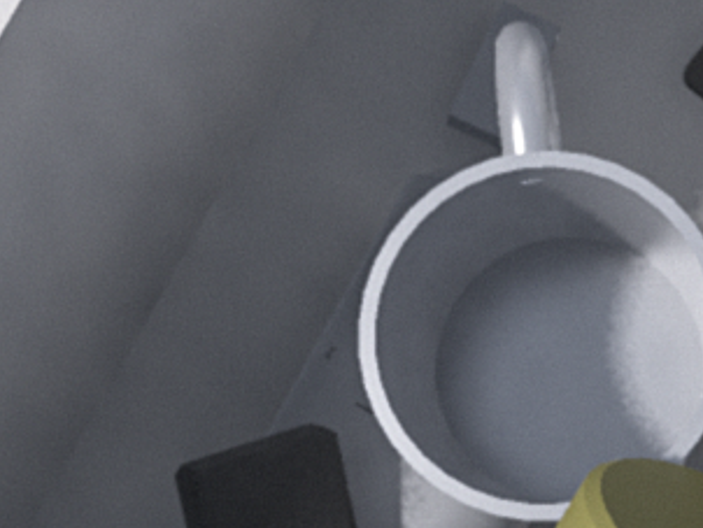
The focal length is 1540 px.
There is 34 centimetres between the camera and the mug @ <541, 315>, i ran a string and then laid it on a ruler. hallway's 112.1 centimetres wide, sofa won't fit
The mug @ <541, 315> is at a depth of 34 centimetres.
